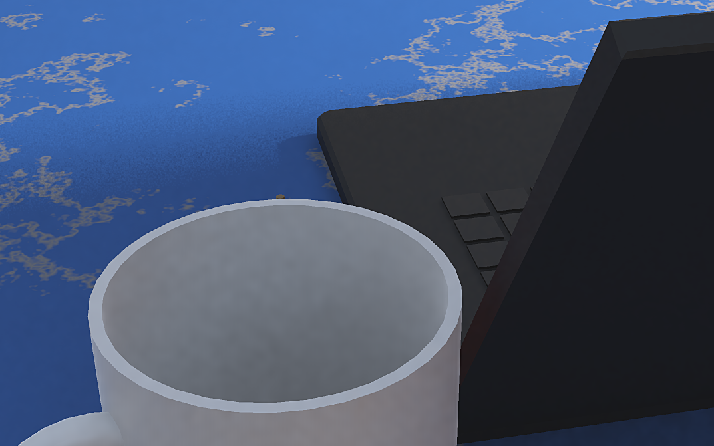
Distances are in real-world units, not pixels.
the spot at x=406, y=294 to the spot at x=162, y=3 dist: 47.5 cm
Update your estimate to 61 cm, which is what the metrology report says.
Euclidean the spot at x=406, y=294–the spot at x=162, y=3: 61 cm
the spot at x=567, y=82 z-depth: 81 cm
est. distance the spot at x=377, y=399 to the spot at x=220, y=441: 4.1 cm
